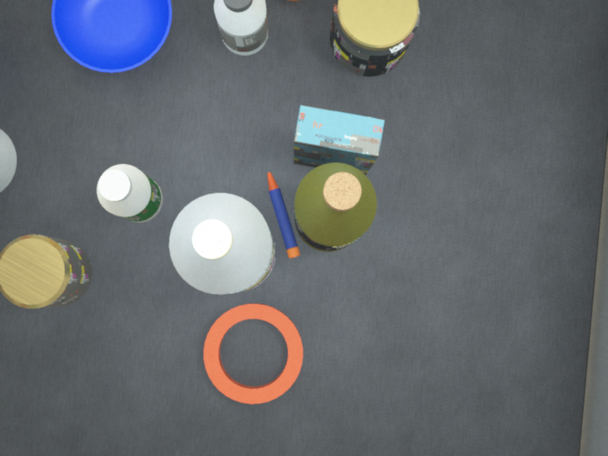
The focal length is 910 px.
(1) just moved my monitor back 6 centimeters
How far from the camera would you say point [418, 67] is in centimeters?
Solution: ~103.9 centimeters.
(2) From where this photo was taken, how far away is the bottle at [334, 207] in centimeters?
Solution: ~72.5 centimeters.
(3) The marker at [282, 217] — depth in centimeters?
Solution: ~101.3 centimeters.
